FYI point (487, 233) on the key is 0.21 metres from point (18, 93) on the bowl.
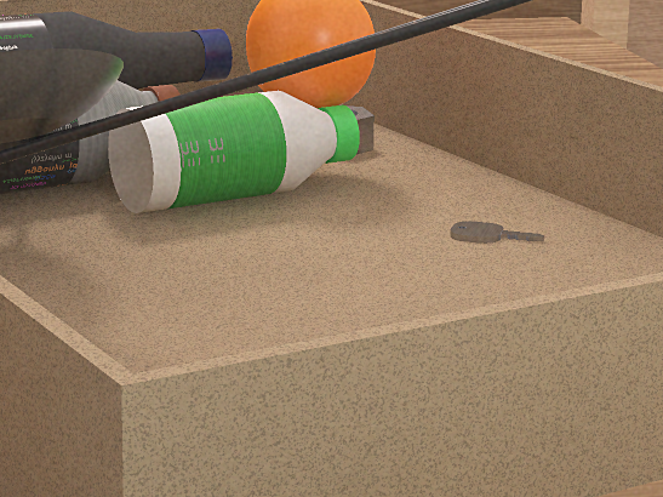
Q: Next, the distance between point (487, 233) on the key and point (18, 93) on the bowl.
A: 0.21 metres.
